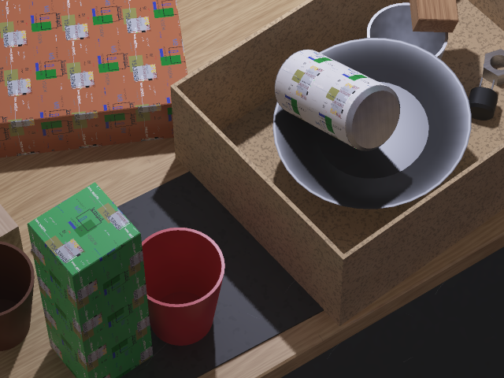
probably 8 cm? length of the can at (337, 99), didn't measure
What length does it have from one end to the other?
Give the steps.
Depth ≈ 180.1 cm
Endpoints: (278, 71), (395, 129)
Span in the image = √((395 - 278)² + (129 - 71)²) = 131 px
Focal length ≈ 1860 px
Actual span = depth × span in the image / focal length = 180.1 × 131 / 1860 = 12.7 cm
